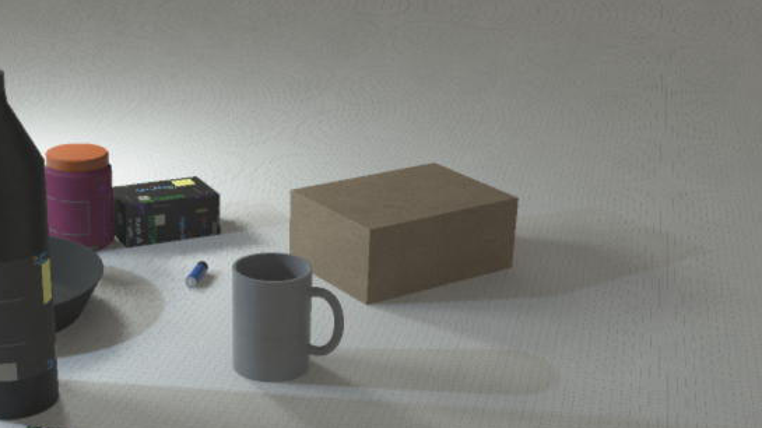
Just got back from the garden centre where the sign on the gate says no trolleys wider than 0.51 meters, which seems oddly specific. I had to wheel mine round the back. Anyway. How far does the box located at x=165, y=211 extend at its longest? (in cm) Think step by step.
Distance ≈ 159.0 cm
Edges: (115, 217), (220, 204)
Size in the image = sqrt((220 - 115)^2 + (217 - 204)^2) = 106 px
Focal length ≈ 1280 px
True size = distance * size in the image / focal length = 159.0 * 106 / 1280 = 13.2 cm
